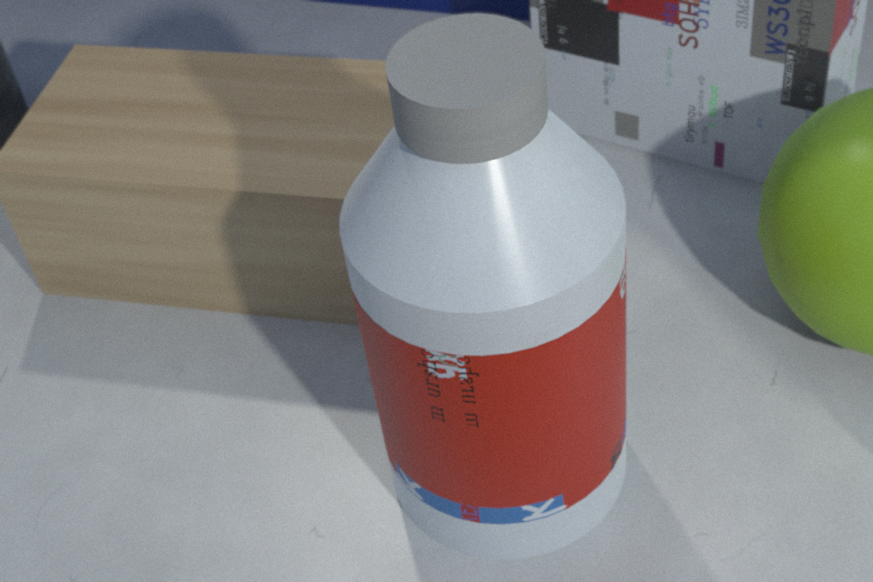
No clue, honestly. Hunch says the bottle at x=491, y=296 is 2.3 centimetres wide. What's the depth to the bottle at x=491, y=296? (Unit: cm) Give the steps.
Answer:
Physical size: about 5.7 cm
Edges: (351, 287), (626, 286)
Size in the image = sqrt((626 - 351)^2 + (287 - 286)^2) = 275 px
Focal length: about 1300 px
Distance from the camera = focal length * physical size / size in the image = 1300 * 5.7 / 275 = 26.9 cm
